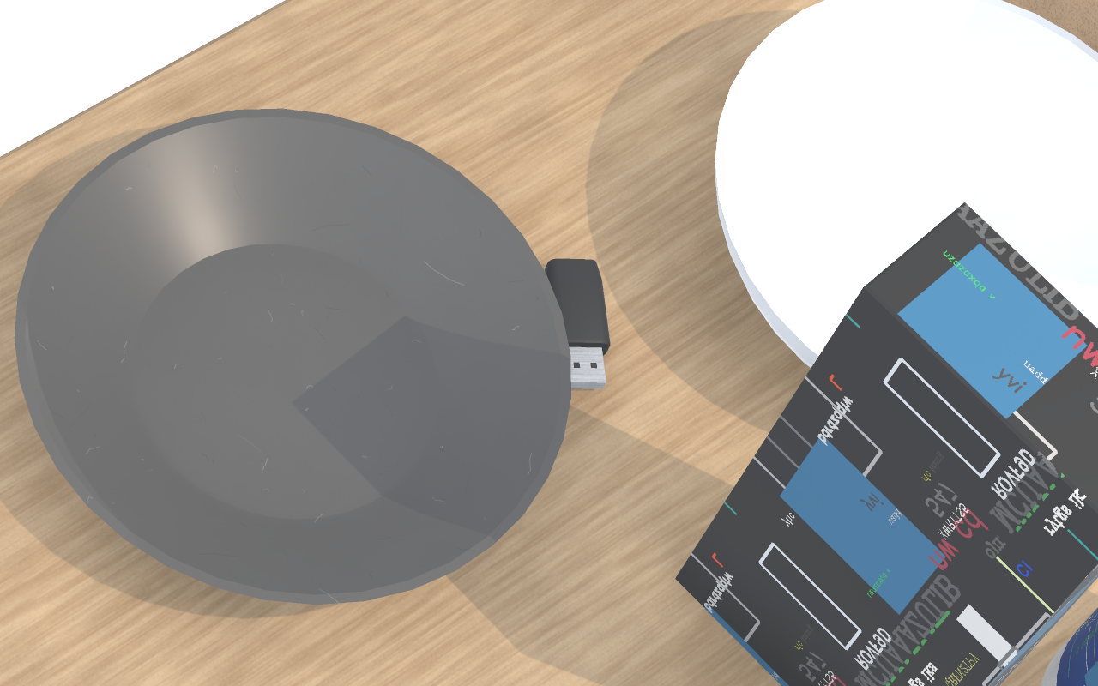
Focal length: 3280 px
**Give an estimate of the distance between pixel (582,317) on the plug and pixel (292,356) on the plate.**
Just about 89 mm.

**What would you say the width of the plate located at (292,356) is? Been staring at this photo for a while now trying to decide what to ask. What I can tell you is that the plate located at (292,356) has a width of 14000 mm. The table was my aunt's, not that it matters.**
I think there's been a mix-up: it looks like 161 mm, not 14000 mm.

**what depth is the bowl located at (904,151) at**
1052 mm.

